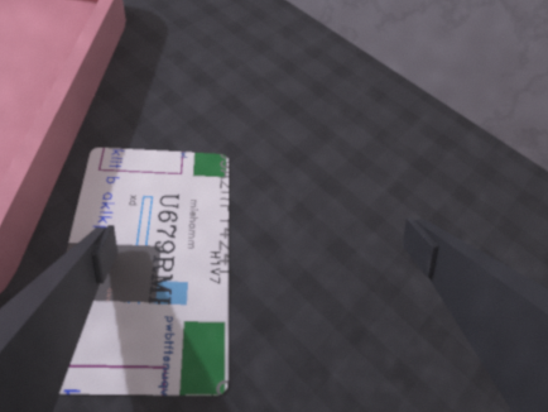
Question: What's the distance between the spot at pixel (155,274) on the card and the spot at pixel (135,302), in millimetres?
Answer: 11 millimetres

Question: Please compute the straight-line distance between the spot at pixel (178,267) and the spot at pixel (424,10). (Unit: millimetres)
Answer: 379 millimetres

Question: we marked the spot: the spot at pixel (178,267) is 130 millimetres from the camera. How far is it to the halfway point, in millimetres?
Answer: 65 millimetres

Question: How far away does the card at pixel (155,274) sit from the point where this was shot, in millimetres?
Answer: 127 millimetres

